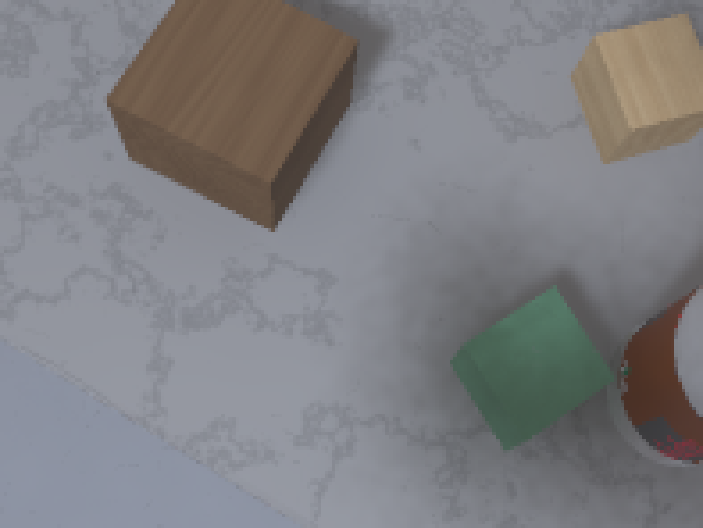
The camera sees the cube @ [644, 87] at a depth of 31.7 cm.
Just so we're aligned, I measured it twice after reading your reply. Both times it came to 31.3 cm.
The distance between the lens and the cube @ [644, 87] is 31.3 cm.
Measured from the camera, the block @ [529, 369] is 29.4 cm away.
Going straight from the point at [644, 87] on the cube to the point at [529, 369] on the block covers 9.2 cm.
